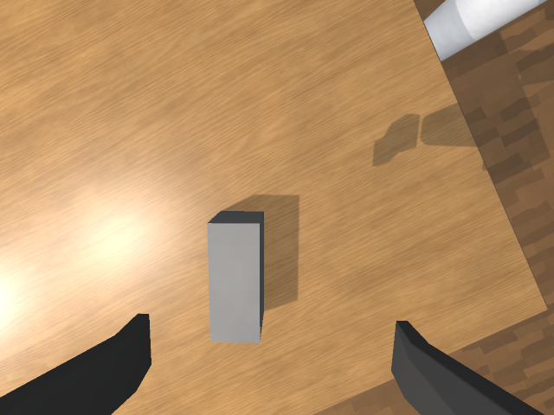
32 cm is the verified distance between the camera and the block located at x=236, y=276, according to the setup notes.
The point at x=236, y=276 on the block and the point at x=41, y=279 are 24 cm apart.
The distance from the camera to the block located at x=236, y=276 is 32 cm.
